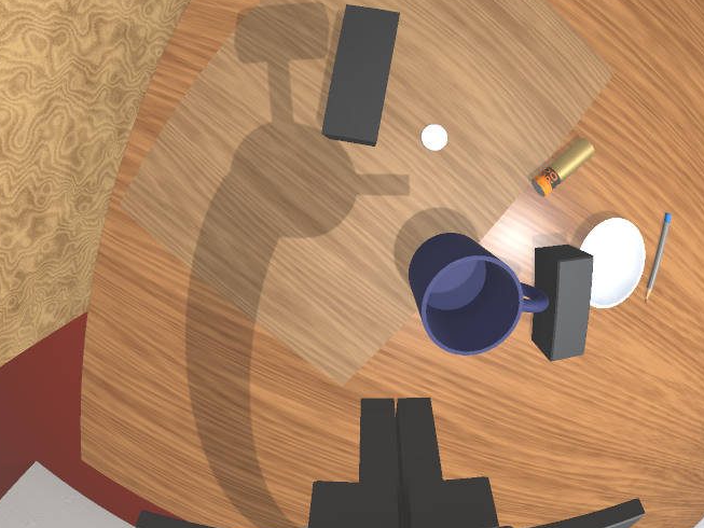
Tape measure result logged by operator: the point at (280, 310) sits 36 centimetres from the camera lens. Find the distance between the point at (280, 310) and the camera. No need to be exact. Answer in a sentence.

I'll go with the given 36 centimetres.

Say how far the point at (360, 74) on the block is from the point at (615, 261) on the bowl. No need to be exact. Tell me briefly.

Straight line: 32 centimetres.

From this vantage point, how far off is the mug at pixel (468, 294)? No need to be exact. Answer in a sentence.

It's 34 centimetres away.

